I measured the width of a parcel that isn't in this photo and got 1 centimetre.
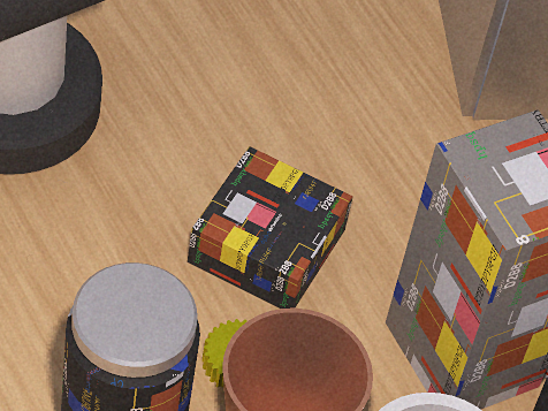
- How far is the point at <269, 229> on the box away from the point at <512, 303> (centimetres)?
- 19cm
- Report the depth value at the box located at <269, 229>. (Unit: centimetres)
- 134.8cm
